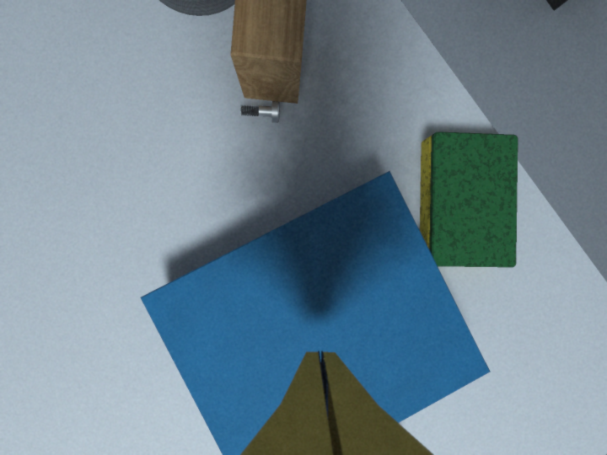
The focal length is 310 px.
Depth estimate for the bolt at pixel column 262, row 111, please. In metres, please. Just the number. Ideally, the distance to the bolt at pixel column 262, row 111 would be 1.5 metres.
0.229
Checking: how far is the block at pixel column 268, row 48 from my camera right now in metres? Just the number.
0.179
